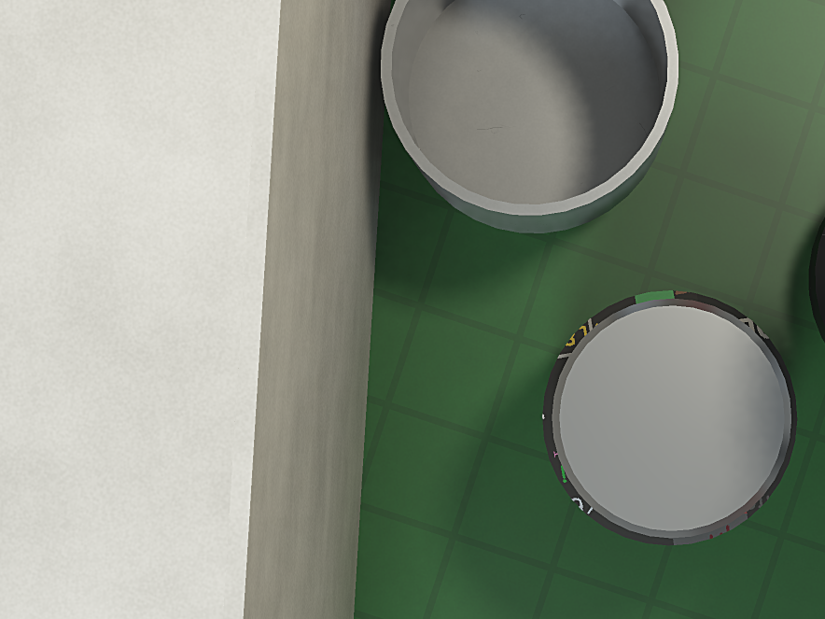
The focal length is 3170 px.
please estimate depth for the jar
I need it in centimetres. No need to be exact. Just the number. 85
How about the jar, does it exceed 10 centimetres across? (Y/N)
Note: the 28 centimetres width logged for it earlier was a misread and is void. N
